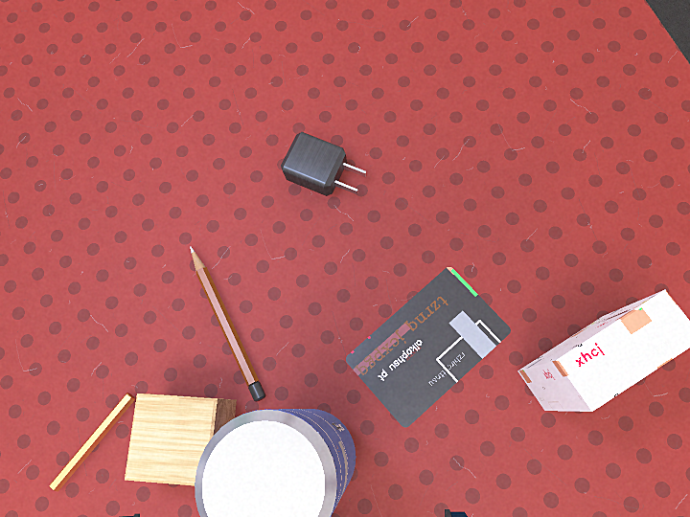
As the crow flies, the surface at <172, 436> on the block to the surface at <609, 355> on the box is 217 mm.
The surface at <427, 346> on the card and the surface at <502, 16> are 228 mm apart.
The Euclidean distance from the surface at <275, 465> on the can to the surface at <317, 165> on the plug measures 201 mm.
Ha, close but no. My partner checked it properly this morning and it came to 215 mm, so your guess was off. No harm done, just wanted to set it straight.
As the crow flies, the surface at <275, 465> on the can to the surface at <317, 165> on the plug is 215 mm.
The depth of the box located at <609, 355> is 286 mm.
